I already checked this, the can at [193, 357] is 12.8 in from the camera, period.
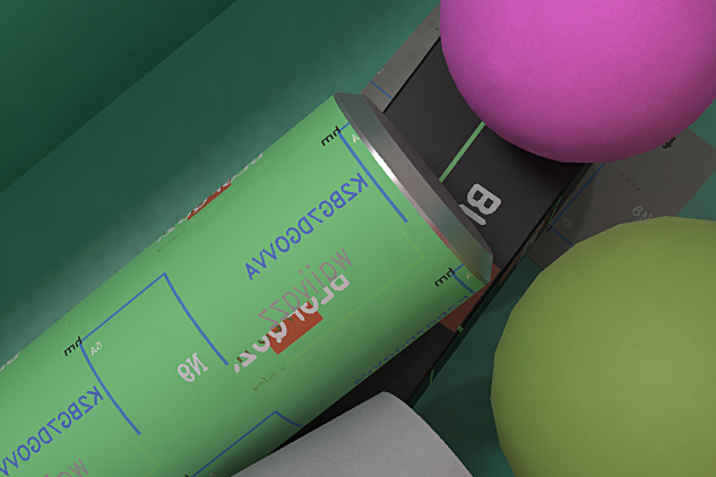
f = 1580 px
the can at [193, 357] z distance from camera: 12.8 in
